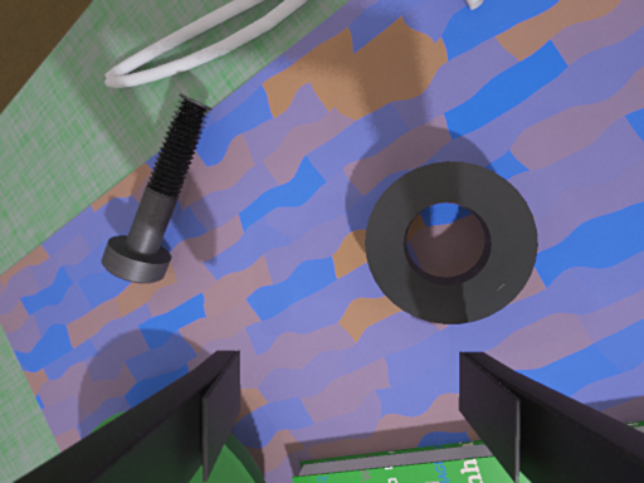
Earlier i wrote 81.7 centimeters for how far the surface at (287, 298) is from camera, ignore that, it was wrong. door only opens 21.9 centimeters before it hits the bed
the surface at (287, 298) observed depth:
18.3 centimeters.
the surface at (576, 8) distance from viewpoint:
13.9 centimeters.
